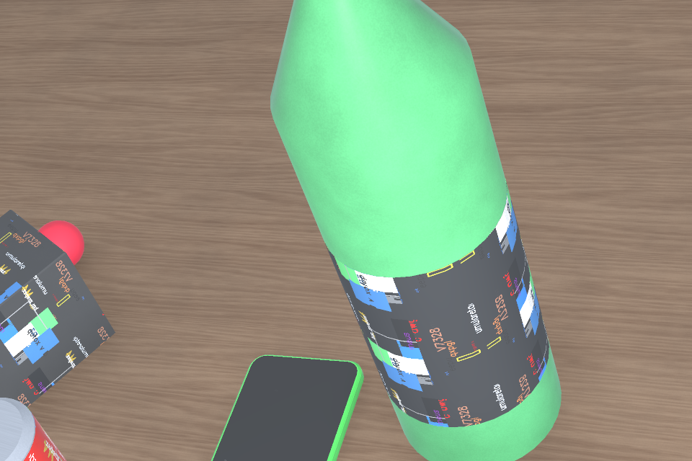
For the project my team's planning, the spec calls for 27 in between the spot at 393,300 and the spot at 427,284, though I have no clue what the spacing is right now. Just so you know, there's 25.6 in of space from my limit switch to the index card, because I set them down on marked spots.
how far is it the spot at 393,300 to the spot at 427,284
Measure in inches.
0.8

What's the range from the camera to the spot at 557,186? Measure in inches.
33

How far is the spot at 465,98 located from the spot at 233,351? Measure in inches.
12

